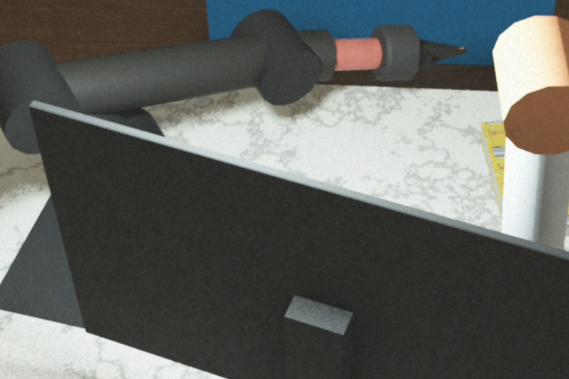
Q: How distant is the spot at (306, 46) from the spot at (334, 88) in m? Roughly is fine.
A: Approx. 0.21m
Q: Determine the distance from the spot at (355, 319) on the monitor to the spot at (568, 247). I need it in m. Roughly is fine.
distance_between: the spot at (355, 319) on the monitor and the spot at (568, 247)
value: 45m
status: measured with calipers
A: That 45m doesn't fit this picture. I'd estimate 0.49m.
